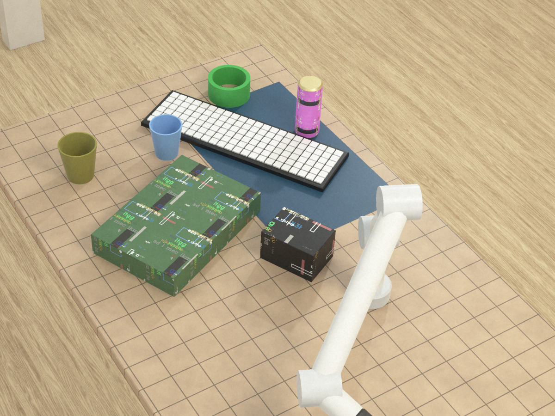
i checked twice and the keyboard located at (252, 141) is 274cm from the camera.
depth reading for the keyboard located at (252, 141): 274cm
